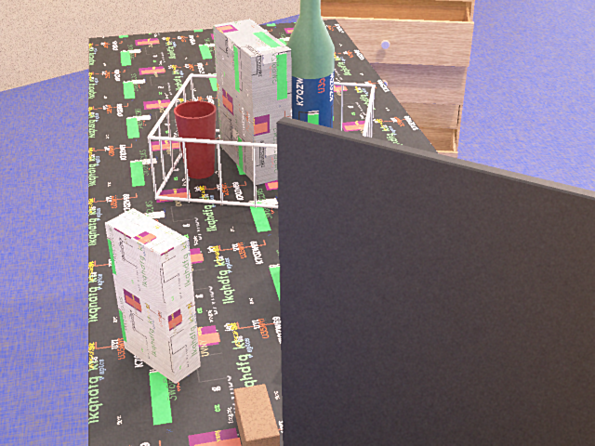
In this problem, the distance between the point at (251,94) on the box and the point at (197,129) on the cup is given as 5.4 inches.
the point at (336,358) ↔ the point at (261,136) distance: 37.3 inches.
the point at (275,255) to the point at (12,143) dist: 134.6 inches.
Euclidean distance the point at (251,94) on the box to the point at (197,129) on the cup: 5.4 inches.
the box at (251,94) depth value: 60.8 inches.
